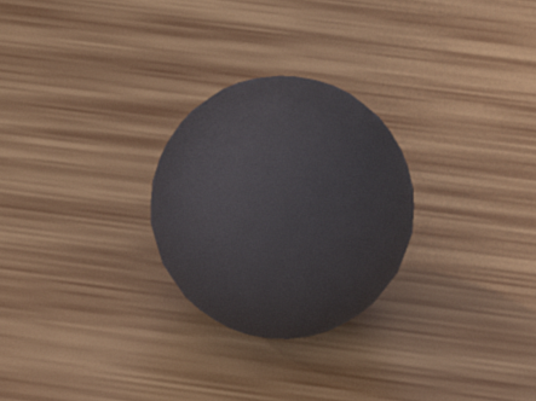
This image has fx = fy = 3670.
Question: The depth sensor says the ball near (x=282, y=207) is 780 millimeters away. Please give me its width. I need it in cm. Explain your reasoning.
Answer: Distance from the camera = 78.0 cm, as given
Edges: (151, 207), (413, 207)
Span in pixels = 413 - 151 = 262 px
True span = distance from the camera × span in pixels / focal length = 78.0 × 262 / 3670 = 5.6 cm
